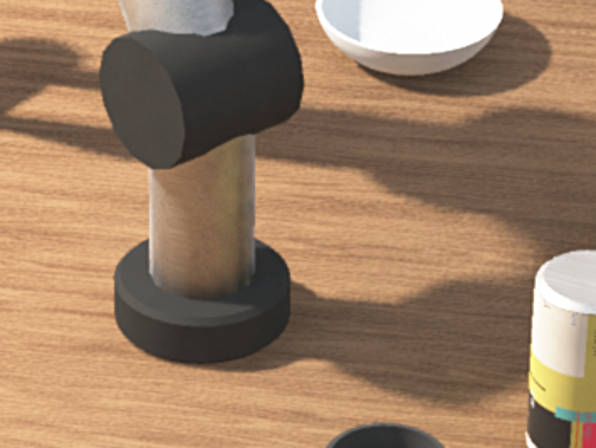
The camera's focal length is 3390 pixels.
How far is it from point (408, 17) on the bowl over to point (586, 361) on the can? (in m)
Approximately 0.56 metres.
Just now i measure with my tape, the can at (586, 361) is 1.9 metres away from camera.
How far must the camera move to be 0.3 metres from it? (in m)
1.6 metres.
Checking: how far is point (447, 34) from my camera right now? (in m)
Approximately 2.37 metres.
